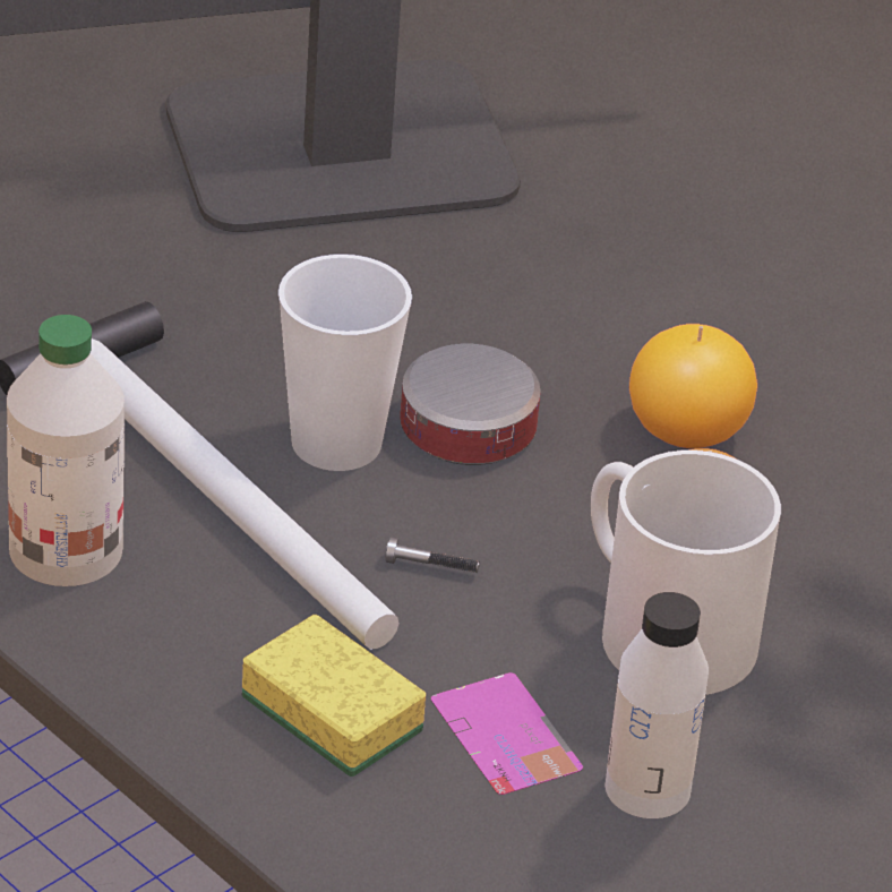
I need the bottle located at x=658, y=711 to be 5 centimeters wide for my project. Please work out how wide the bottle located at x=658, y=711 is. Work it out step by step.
Depth ≈ 199.0 cm
Edges: (616, 698), (701, 711)
Size in pixels = sqrt((701 - 616)^2 + (711 - 698)^2) = 86 px
Focal length ≈ 3690 px
True size = depth * size in pixels / focal length = 199.0 * 86 / 3690 = 4.6 cm
